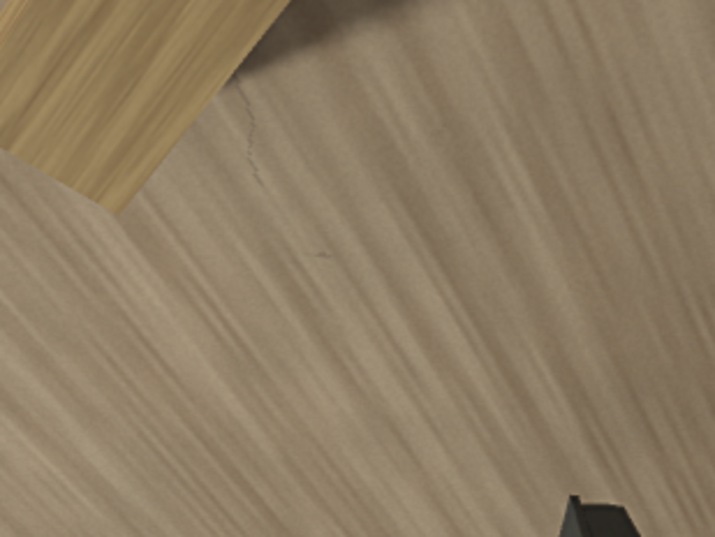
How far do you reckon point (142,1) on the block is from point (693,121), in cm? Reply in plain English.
That's roughly 10.3 cm.

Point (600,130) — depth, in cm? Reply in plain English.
21.3 cm or so.

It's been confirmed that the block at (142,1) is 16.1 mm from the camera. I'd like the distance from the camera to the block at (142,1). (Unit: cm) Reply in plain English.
I think there's been a mix-up: it looks like 16.1 cm, not 16.1 mm.

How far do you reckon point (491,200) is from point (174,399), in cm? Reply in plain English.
approx 7.7 cm

